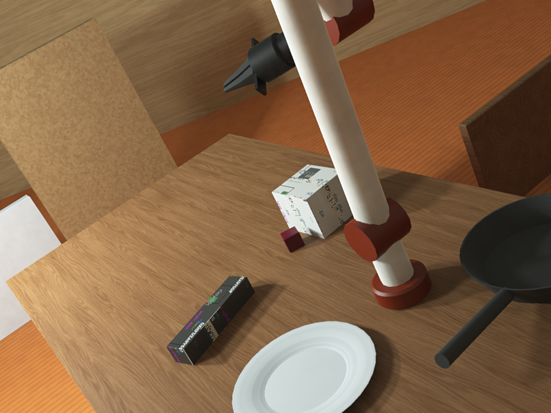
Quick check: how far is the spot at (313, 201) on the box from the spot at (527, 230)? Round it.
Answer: Around 41 cm
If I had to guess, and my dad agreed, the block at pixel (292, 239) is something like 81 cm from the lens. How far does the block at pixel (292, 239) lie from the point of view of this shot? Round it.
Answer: Around 141 cm
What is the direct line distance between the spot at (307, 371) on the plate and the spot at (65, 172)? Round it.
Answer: Around 215 cm
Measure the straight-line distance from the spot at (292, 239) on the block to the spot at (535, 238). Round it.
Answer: Around 47 cm
